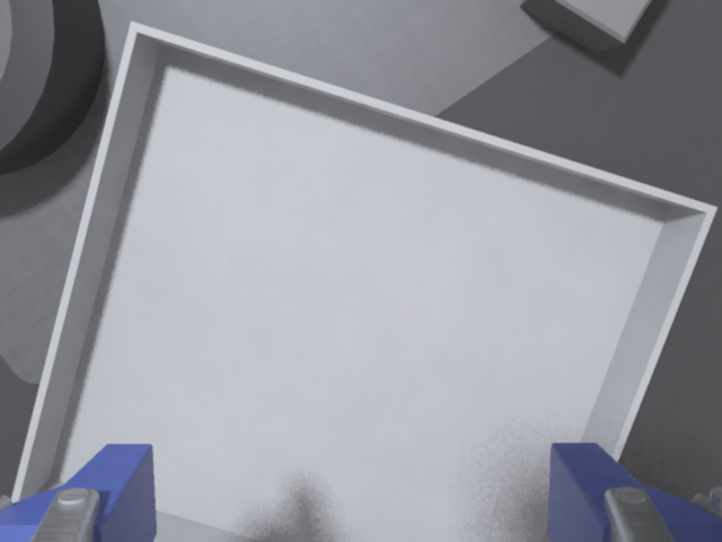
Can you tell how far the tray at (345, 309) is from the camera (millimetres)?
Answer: 300
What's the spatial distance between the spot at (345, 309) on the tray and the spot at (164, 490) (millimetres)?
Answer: 105
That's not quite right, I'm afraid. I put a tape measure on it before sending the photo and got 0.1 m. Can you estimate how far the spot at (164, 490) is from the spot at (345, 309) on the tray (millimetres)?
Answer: 100
